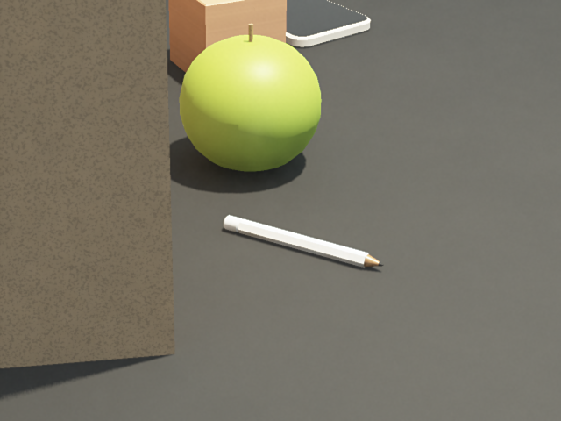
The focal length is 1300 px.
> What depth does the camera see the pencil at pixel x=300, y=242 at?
25.9 inches
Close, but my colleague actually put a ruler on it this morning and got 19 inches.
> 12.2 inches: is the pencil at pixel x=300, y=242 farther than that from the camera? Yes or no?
yes
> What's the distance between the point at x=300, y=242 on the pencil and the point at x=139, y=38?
5.3 inches
